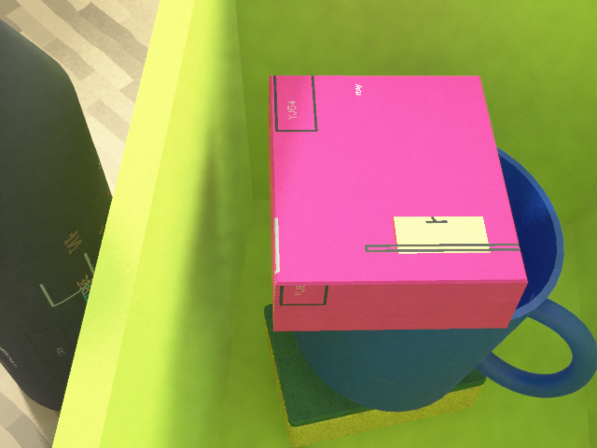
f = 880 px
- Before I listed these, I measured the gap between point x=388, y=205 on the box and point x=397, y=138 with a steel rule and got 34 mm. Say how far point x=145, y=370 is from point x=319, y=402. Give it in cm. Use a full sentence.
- The 3D distance between point x=145, y=370 and point x=319, y=402 comes to 18.5 cm.
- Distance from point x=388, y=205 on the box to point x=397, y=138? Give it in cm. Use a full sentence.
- A string stretched from point x=388, y=205 on the box to point x=397, y=138 would measure 3.4 cm.
